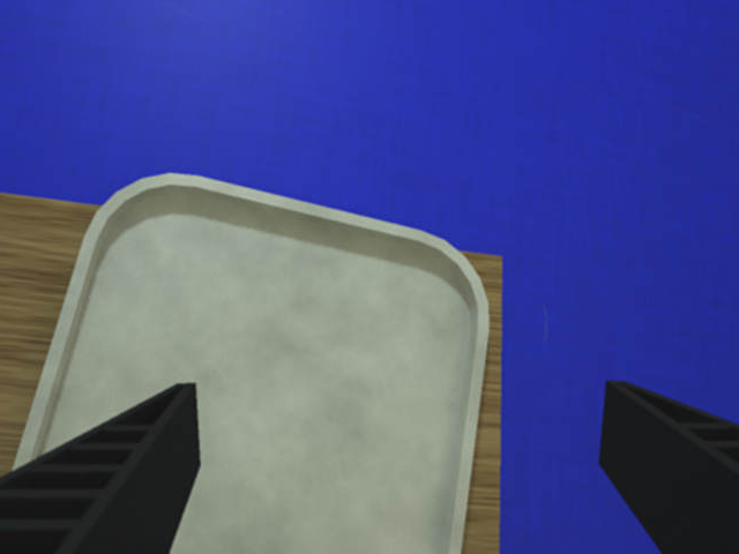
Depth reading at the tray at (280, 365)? Around 392 mm
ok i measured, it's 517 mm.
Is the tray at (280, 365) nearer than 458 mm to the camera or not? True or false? False
